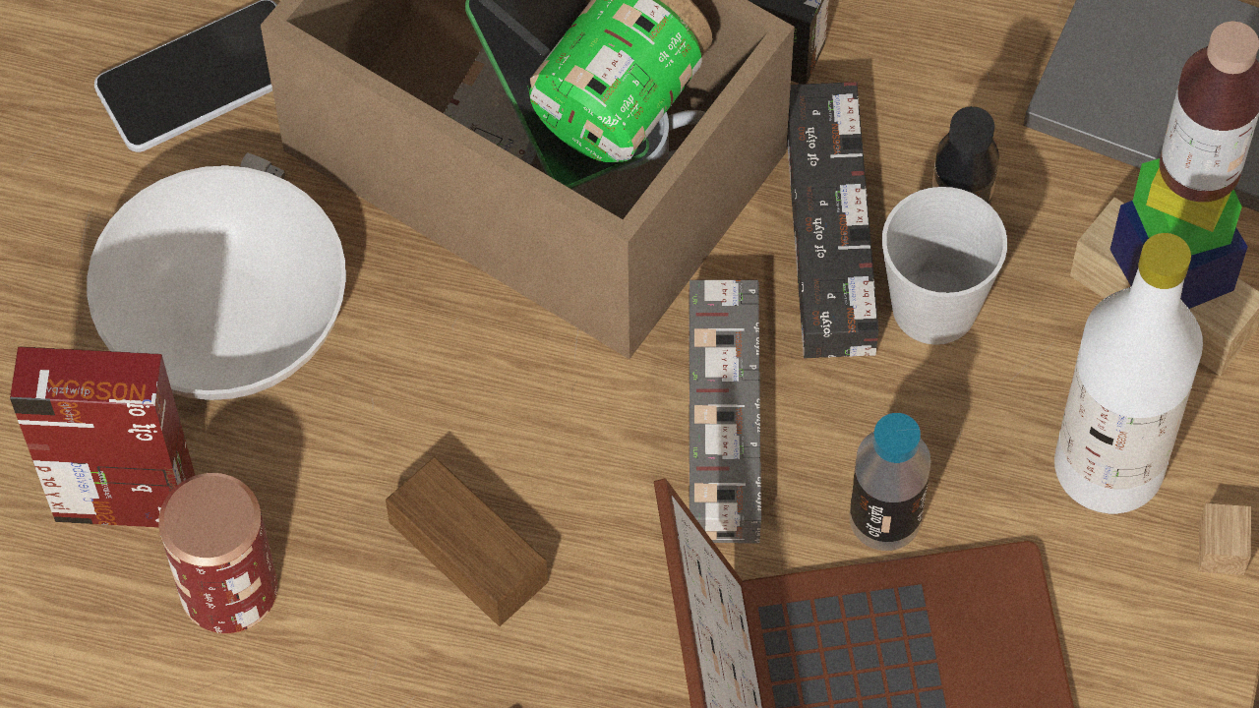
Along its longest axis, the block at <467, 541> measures 0.12m.
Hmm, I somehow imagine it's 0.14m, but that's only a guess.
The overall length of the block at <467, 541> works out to 0.12m.
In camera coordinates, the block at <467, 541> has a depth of 2.36m.
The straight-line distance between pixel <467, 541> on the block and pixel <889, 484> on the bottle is 0.28m.
